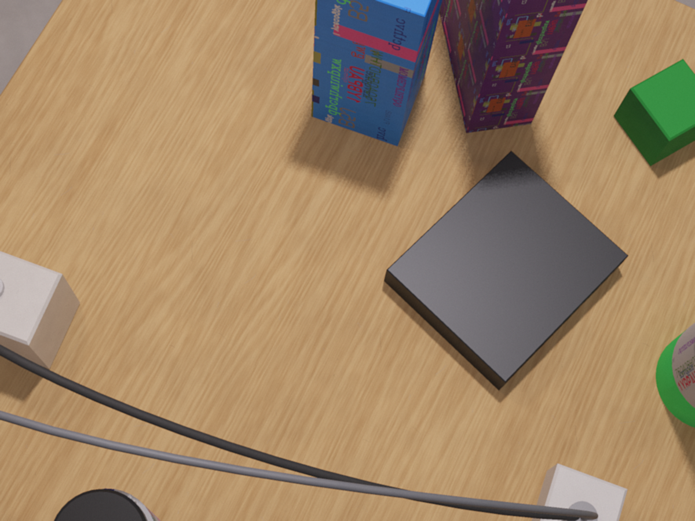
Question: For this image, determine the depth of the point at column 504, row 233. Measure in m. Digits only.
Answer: 0.868

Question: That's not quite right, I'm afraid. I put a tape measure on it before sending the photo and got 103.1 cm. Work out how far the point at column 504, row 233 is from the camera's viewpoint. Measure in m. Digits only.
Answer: 1.031

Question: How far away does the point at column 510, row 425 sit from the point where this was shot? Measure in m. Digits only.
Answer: 1.011

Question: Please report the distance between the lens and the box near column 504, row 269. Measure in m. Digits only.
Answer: 1.02

